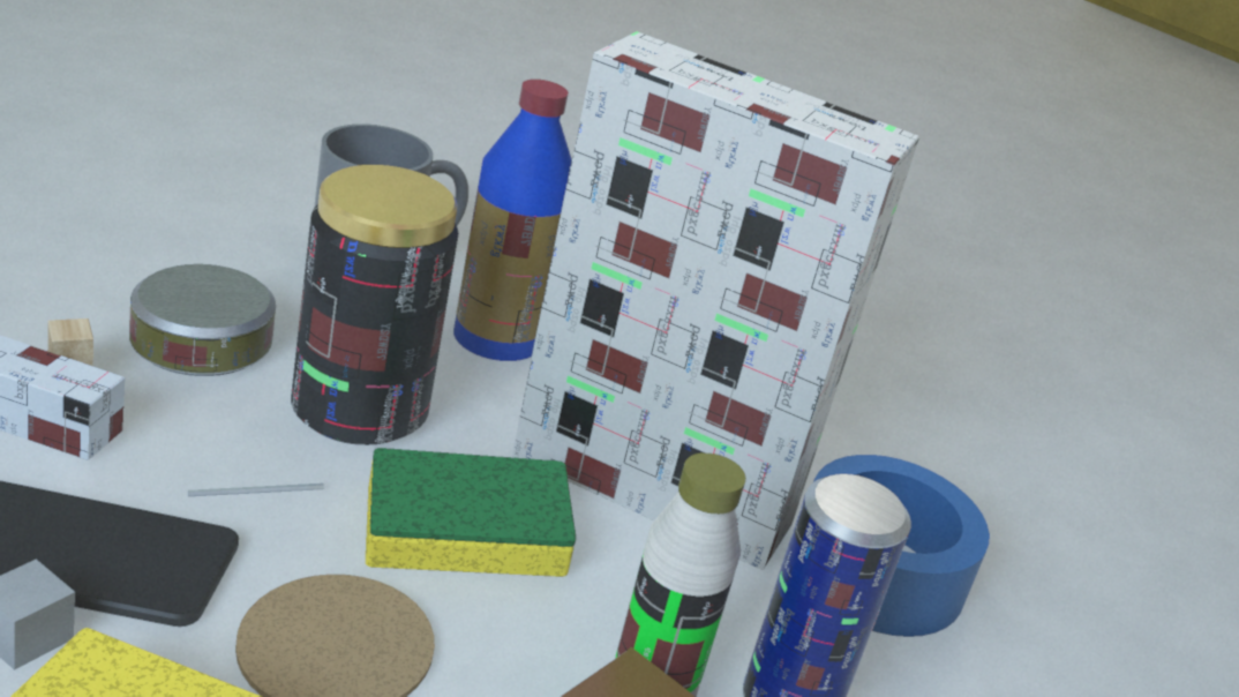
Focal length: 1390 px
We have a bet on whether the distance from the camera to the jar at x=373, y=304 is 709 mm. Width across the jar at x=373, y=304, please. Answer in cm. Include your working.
Depth ~ 79.8 cm
Edge pixels: (303, 296), (444, 314)
Apparent size = sqrt((444 - 303)**2 + (314 - 296)**2) = 142 px
Actual size = depth * apparent size / focal length = 79.8 * 142 / 1390 = 8.2 cm
